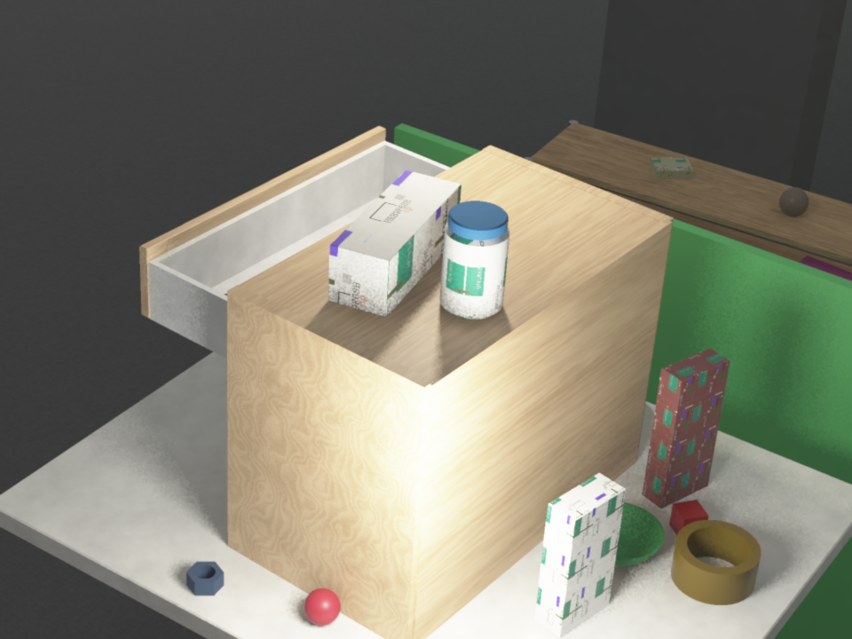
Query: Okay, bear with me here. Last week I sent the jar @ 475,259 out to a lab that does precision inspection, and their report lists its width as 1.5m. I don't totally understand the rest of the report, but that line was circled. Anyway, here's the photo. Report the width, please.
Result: 1.5m can't be right. It looks like about 0.07m.
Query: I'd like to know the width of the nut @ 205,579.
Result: 0.04m
